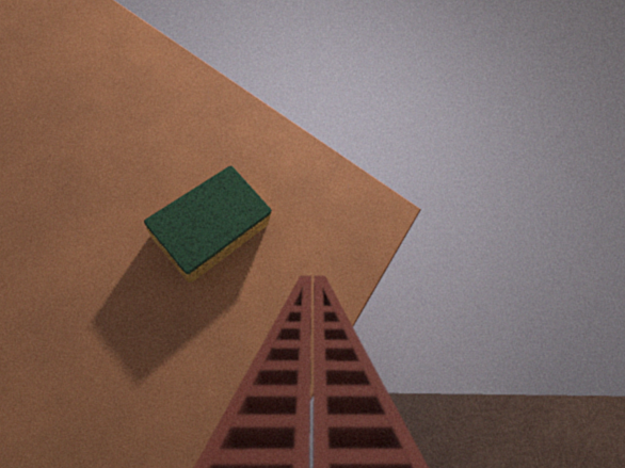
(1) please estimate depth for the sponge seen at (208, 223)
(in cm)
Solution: Around 33 cm
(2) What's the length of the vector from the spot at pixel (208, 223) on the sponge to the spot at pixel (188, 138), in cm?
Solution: Around 11.3 cm
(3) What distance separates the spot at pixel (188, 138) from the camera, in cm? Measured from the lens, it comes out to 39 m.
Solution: 39 m can't be right. It looks like about 39.2 cm.
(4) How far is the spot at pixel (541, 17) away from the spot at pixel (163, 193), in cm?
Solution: Around 253.4 cm
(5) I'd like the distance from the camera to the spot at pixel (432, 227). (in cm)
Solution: Around 148.8 cm
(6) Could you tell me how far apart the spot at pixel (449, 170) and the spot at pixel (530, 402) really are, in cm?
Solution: Around 111.7 cm
